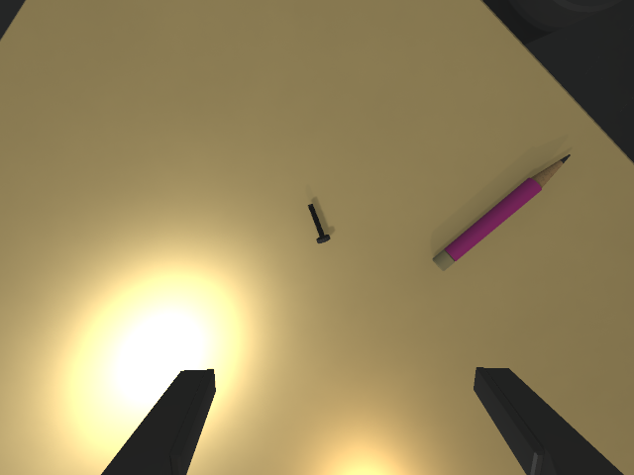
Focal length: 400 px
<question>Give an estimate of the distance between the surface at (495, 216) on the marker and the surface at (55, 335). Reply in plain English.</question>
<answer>The distance is about 0.408 m.</answer>
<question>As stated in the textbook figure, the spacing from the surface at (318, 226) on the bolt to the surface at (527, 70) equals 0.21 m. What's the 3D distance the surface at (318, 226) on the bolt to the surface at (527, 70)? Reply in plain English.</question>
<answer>Using the given value, 0.21 m.</answer>
